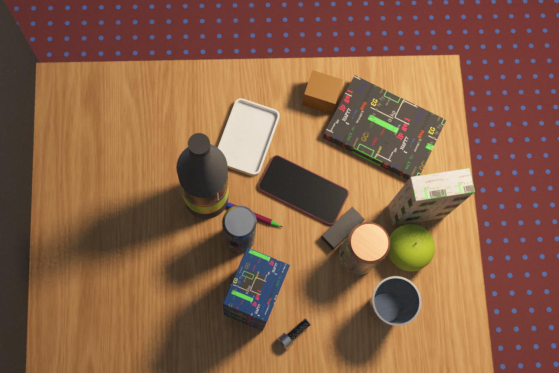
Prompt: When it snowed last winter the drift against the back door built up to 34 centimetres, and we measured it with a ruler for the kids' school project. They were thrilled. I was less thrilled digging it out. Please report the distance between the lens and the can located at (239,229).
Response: about 122.2 centimetres

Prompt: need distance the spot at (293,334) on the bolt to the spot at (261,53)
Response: about 108.9 centimetres

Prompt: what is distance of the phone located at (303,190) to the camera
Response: about 137.4 centimetres

